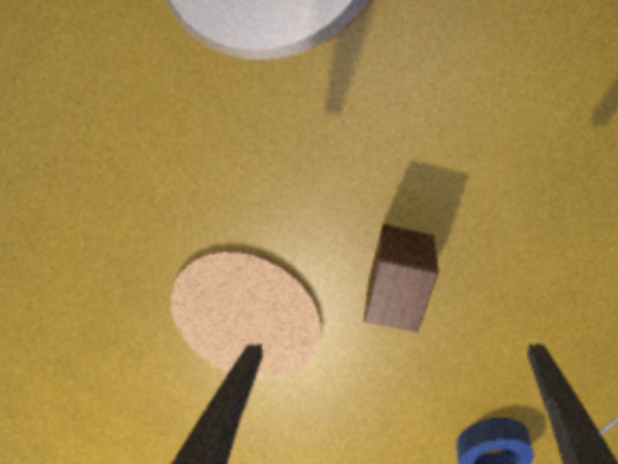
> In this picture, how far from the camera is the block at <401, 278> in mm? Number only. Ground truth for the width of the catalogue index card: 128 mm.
186
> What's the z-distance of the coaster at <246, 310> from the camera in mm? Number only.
248
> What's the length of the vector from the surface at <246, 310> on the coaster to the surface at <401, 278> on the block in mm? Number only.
98
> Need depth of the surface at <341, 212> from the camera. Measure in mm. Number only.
216
